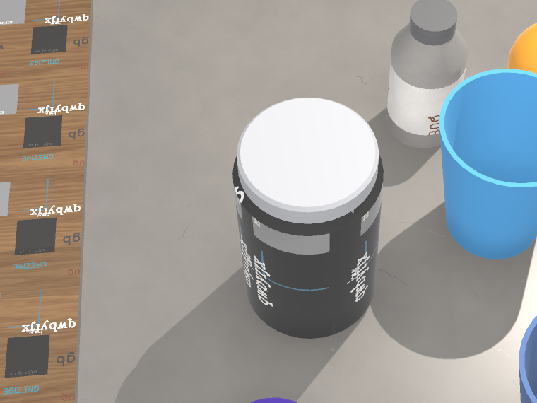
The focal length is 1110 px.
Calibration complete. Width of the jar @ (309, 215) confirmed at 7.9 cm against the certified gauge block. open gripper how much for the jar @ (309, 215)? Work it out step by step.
True size = 7.9 cm (given)
Answer: 7.9 cm
